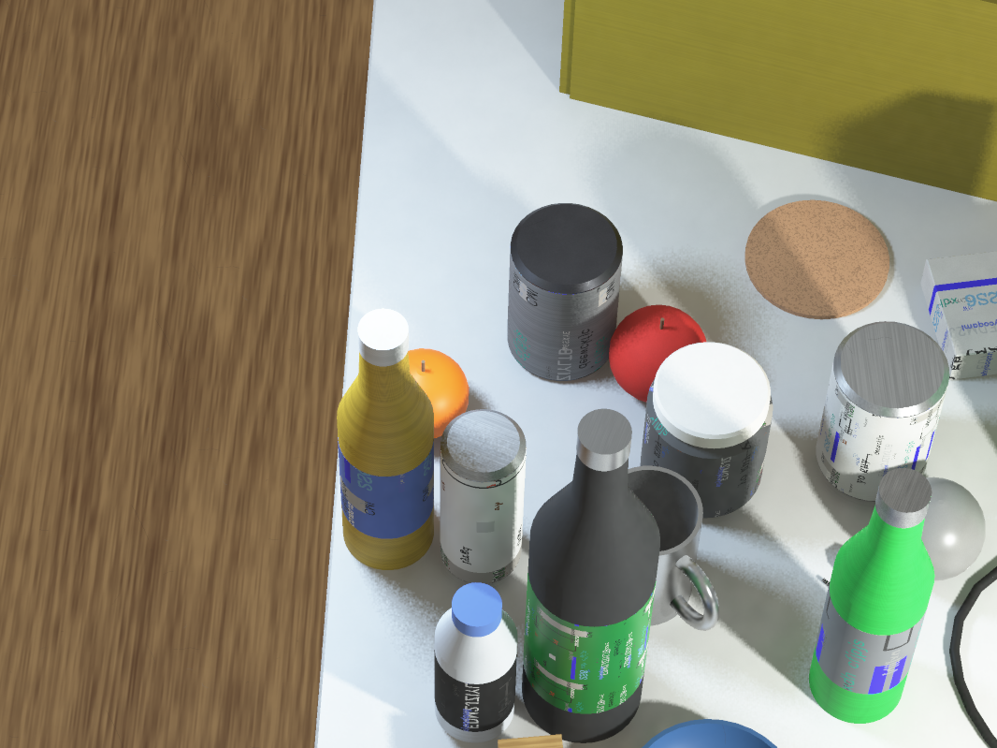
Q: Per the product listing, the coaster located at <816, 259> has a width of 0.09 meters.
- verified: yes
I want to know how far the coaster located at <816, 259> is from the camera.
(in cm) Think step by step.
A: Physical size = 9.0 cm (given)
Endpoints: (744, 259), (888, 259)
Size in the image = 888 - 744 = 144 px
Focal length ≈ 2860 px
Depth = focal length * physical size / size in the image = 2860 * 9.0 / 144 = 178.8 cm
